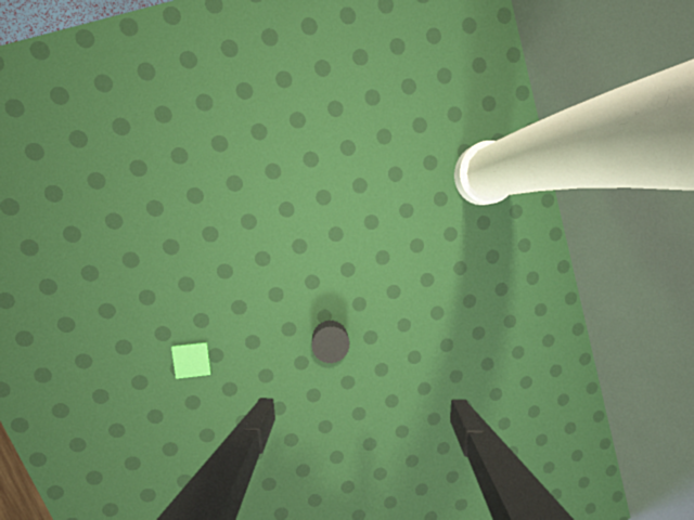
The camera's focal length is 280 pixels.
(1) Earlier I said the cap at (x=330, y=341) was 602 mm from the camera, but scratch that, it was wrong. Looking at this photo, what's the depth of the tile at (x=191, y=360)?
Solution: about 400 mm
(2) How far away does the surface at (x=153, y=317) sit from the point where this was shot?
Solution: about 393 mm
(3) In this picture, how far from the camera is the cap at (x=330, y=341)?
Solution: about 393 mm
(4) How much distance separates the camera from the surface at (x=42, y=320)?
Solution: about 378 mm
